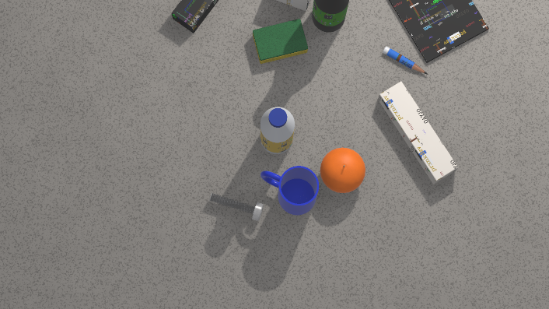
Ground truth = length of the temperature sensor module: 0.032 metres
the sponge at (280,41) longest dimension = 0.09 metres
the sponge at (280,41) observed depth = 2.38 metres
